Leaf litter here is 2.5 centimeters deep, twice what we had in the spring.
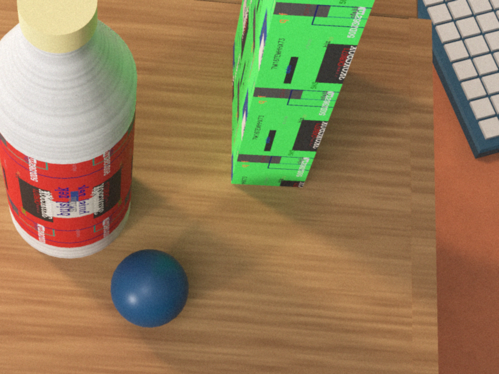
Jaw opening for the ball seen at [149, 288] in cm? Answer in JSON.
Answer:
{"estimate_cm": 4}
